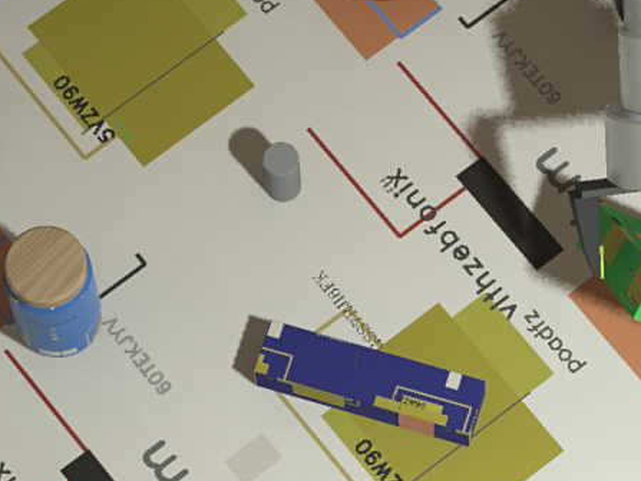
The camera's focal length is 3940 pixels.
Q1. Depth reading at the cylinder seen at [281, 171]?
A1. about 3.12 metres

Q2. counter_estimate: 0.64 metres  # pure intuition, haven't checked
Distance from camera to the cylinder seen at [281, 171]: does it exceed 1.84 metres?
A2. yes

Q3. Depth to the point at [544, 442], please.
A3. about 3.1 metres

